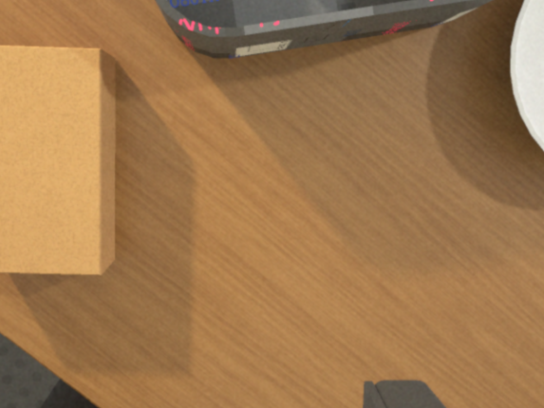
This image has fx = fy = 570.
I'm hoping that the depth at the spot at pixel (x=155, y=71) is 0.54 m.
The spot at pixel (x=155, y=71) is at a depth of 0.37 m.
